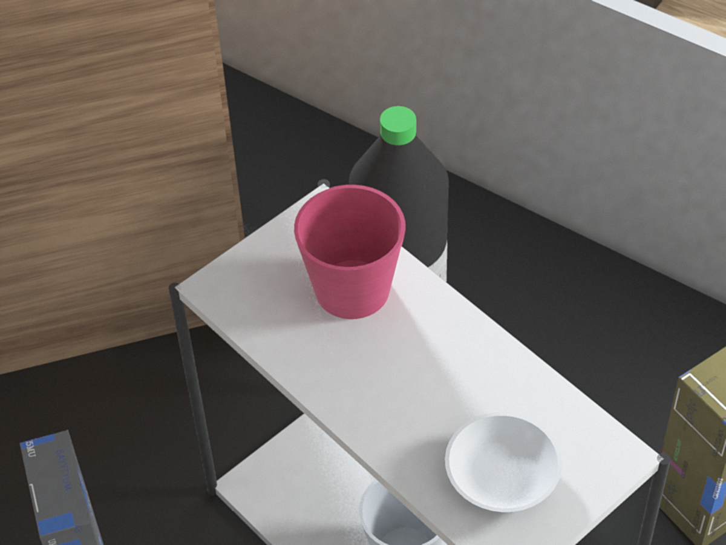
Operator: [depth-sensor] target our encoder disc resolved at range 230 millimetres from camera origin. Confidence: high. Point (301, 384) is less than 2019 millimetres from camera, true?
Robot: yes
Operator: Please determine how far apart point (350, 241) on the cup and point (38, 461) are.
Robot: Somewhere around 306 millimetres.
